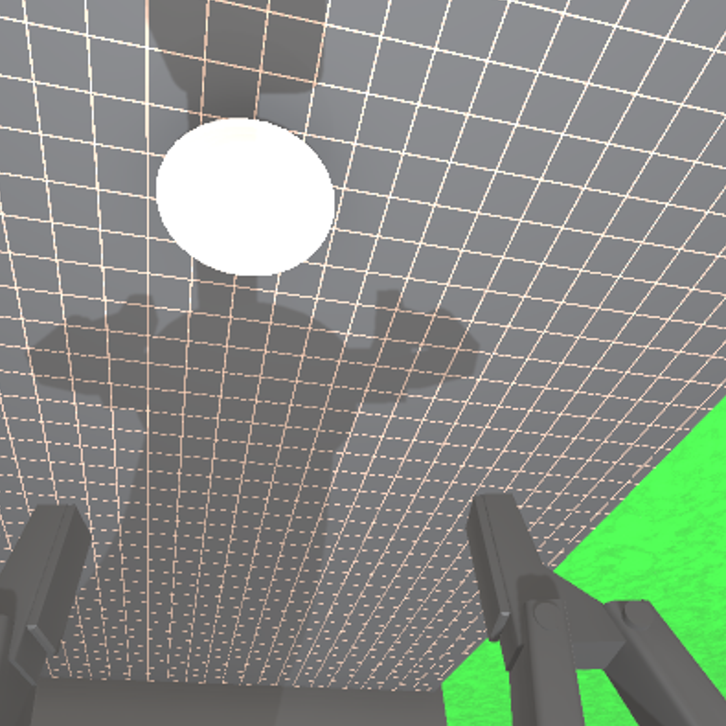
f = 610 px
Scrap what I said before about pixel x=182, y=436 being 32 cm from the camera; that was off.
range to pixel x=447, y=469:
44 cm
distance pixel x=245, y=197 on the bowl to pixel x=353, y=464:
22 cm
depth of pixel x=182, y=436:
40 cm
